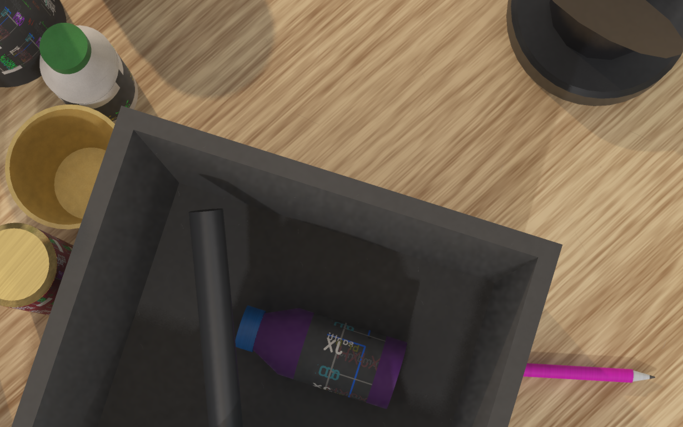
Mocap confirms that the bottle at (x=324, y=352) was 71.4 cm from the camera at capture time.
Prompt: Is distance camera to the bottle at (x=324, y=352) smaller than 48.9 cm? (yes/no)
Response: No.

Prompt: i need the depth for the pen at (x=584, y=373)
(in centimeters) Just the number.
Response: 74.5

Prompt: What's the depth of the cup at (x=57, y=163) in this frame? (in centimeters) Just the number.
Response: 75.9

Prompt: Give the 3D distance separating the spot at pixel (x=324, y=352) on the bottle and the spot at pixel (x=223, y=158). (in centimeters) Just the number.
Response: 16.1

